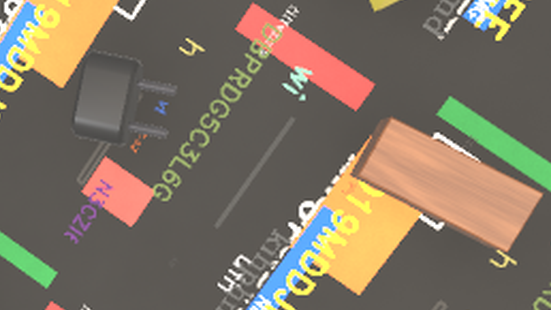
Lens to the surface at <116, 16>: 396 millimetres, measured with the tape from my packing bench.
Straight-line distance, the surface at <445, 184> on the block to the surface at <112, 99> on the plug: 179 millimetres.
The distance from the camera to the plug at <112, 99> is 364 millimetres.
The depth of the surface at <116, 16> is 396 millimetres.
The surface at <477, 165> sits 376 millimetres from the camera.
